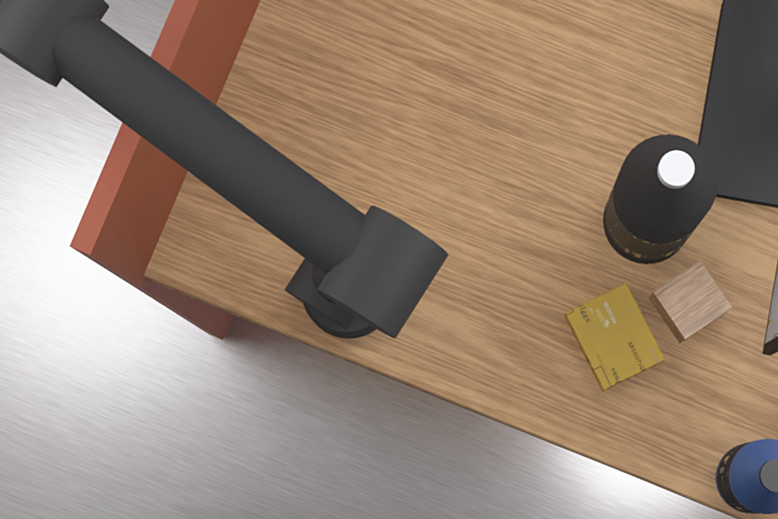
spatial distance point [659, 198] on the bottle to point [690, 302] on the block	0.23 m
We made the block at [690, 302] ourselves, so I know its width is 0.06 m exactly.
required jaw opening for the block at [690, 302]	0.06 m
